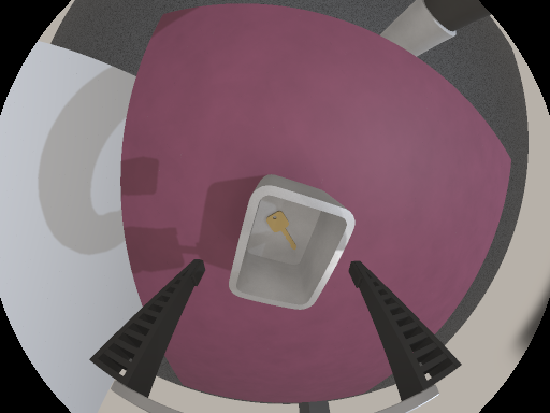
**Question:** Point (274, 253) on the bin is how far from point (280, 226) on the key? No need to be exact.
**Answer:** around 0.04 meters

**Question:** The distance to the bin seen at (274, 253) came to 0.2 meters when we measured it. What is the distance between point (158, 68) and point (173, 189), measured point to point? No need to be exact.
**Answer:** around 0.16 meters

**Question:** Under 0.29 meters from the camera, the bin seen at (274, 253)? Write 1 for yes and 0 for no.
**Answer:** 1

